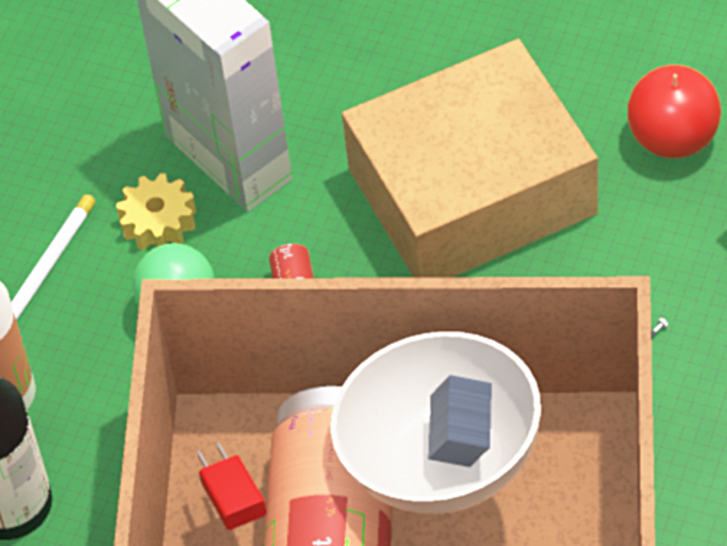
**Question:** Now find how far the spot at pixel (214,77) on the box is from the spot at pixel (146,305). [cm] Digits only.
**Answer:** 16

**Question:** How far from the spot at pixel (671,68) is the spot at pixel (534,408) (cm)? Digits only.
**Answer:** 31

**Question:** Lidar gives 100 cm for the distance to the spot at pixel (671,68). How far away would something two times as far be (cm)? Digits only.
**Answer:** 200

